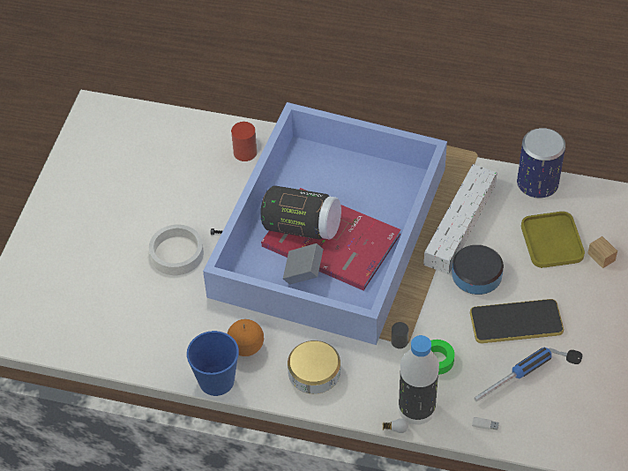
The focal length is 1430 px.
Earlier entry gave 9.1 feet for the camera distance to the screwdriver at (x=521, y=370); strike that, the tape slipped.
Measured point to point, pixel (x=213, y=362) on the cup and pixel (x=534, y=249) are 1.9 feet apart.
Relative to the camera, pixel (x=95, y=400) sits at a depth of 6.6 feet.
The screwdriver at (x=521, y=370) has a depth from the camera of 7.5 feet.
